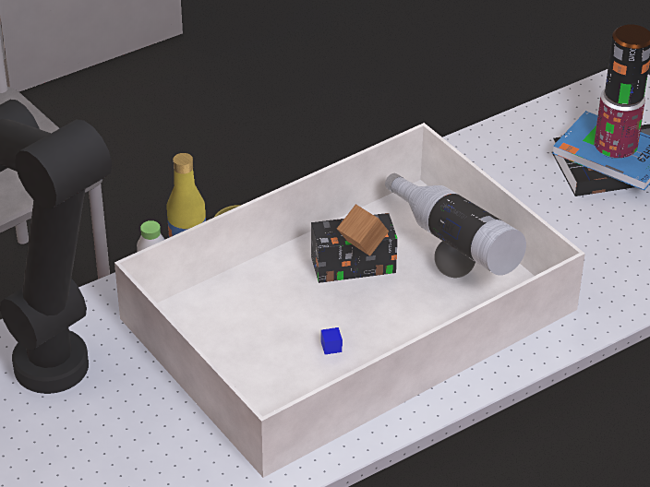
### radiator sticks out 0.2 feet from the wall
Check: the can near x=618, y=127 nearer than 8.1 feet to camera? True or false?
False.

